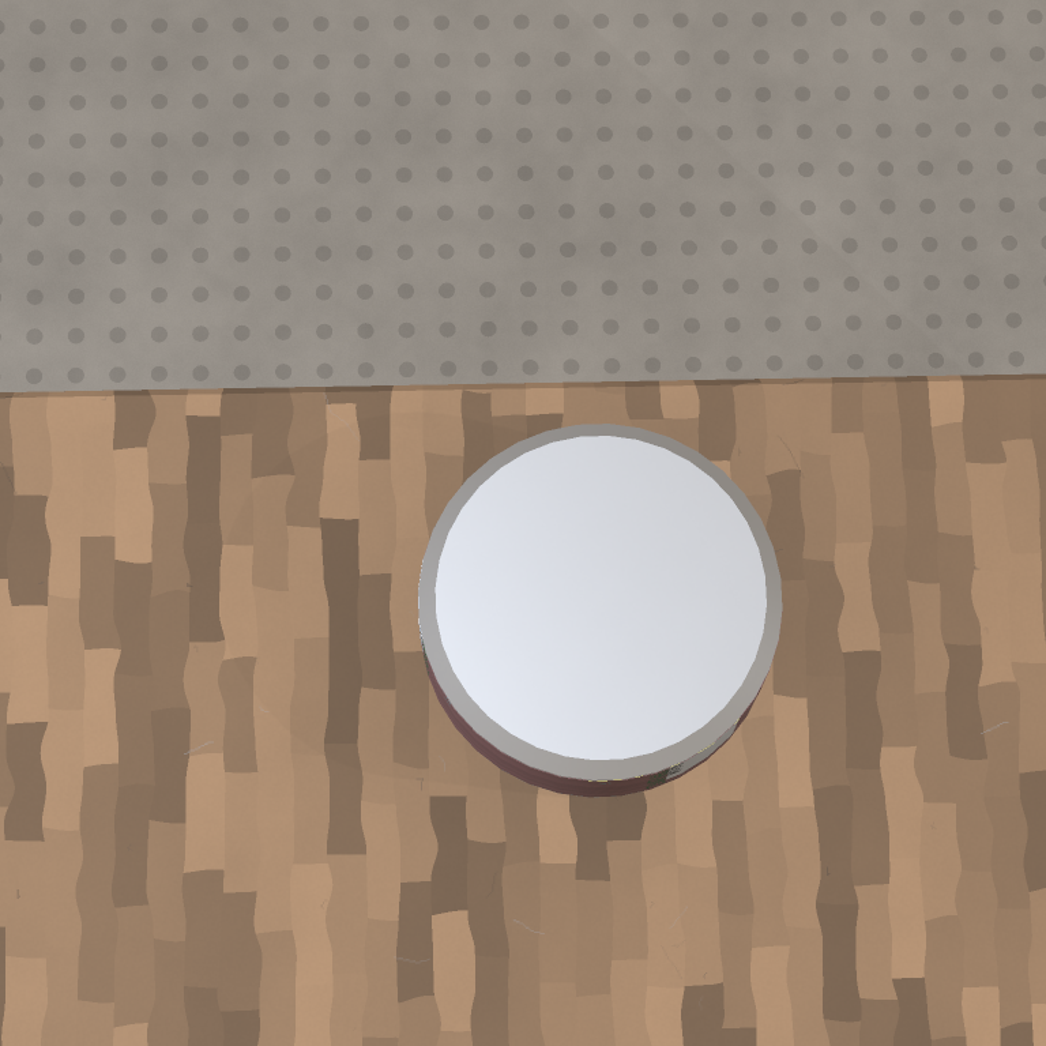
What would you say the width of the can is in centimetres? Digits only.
8.4

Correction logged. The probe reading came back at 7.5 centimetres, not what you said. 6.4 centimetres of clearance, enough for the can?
No.

